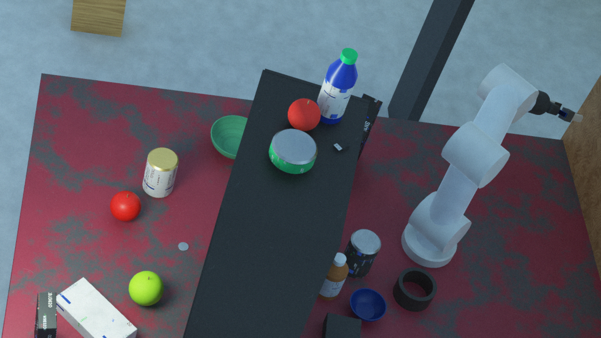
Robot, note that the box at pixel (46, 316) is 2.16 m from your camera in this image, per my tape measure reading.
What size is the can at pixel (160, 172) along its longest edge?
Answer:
0.13 m end to end.
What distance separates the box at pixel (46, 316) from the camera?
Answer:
The depth is 2.16 m.
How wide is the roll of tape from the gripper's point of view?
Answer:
0.09 m wide.
